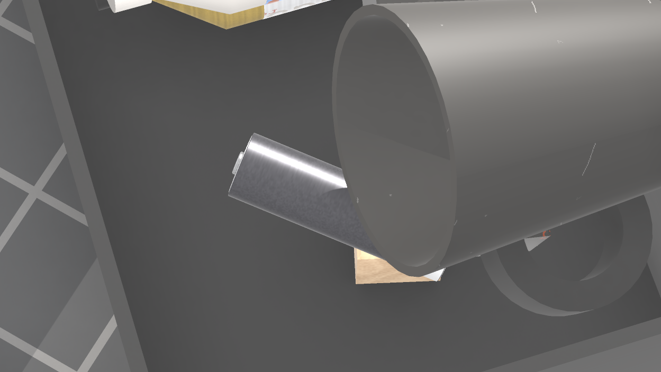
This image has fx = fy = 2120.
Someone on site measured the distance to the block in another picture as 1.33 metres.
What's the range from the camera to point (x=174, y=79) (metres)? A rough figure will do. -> 0.82
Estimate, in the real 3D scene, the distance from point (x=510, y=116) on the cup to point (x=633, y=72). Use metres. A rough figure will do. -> 0.04
